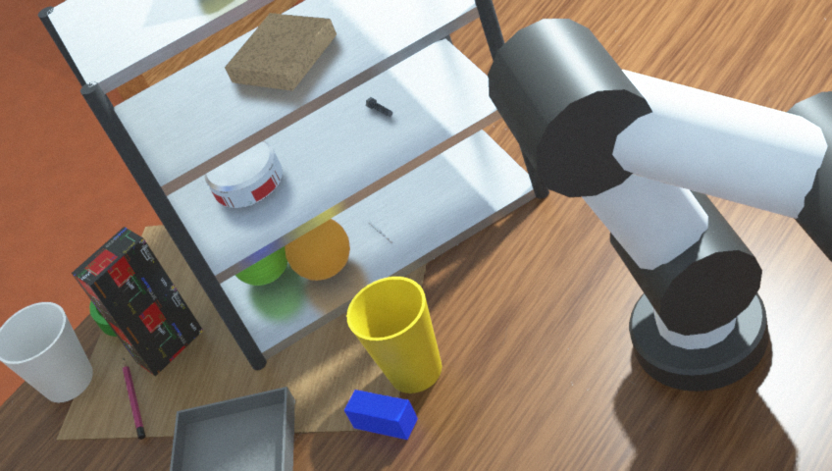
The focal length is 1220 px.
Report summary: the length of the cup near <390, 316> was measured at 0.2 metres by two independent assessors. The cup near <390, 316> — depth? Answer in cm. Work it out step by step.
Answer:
Actual size ~ 20.0 cm (from the question)
Endpoints: (378, 279), (407, 393)
Size in pixels = sqrt((407 - 378)**2 + (393 - 279)**2) = 118 px
Depth = focal length * actual size / size in pixels = 1220 * 20.0 / 118 = 206.8 cm
